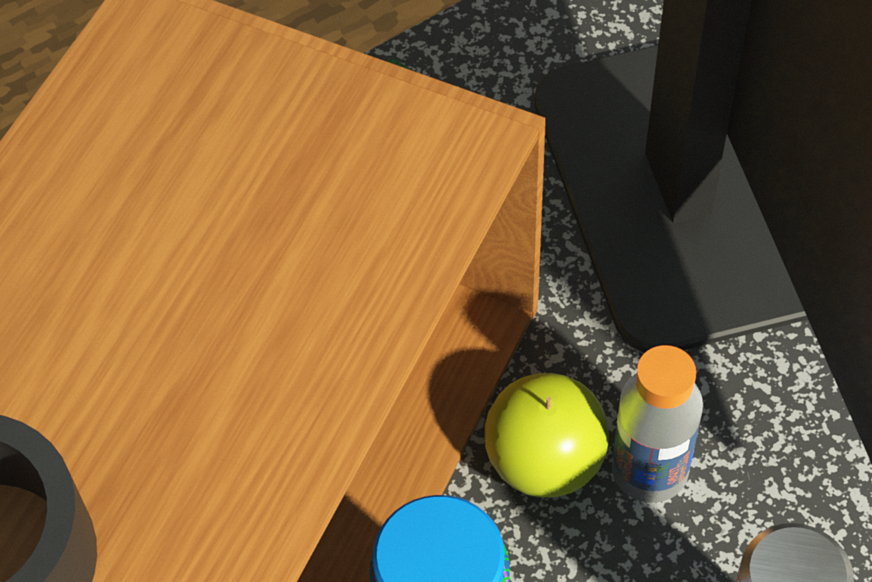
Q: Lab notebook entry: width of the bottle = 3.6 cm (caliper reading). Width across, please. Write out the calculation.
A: Real span ≈ 3.6 cm (given)
There's nothing to calculate: the width is 3.6 cm.
